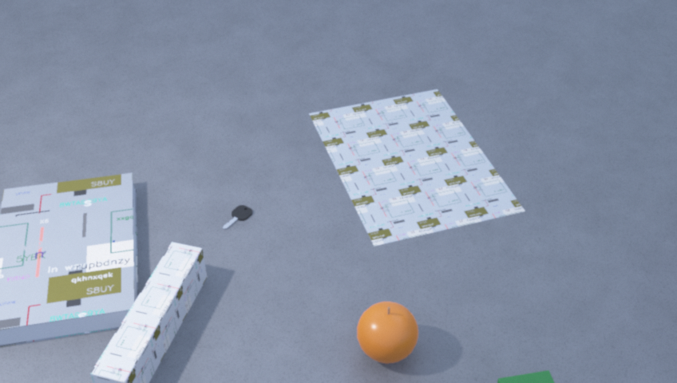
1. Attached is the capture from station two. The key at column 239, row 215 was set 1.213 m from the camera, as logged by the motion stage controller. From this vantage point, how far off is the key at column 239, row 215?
1.213 m
